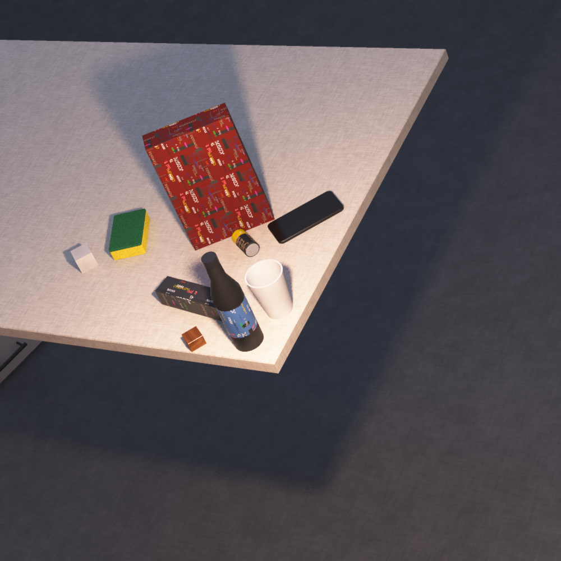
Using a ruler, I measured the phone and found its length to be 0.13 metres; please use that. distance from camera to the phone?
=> around 2.88 metres
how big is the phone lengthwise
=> 0.13 metres
